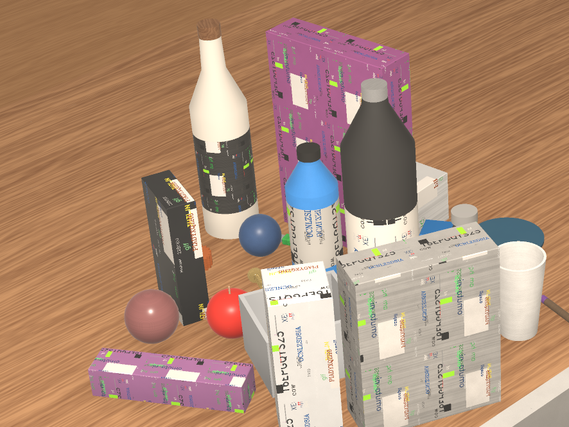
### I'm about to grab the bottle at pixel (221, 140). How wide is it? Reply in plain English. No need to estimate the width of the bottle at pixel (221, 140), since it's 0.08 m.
0.08 m wide.

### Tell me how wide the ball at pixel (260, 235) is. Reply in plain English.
0.06 m wide.

